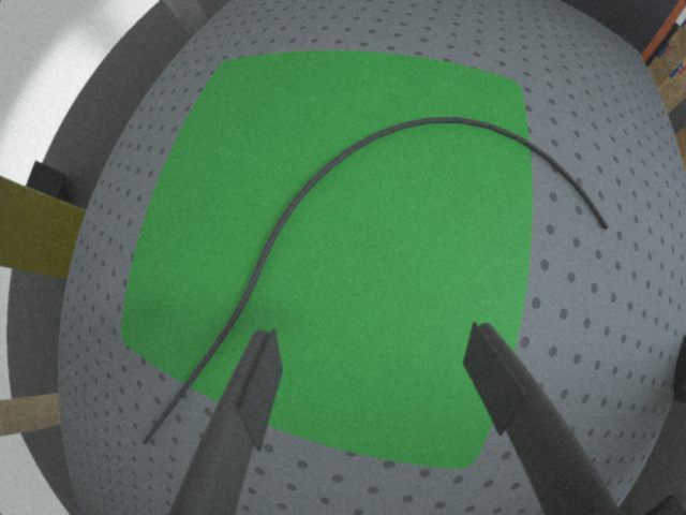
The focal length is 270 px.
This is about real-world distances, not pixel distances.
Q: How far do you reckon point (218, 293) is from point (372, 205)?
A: I get 13.3 centimetres.
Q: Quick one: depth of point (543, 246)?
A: Somewhere near 15.8 centimetres.
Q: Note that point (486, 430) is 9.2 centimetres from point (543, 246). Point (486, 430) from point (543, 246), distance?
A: It's 9.2 centimetres, as stated.
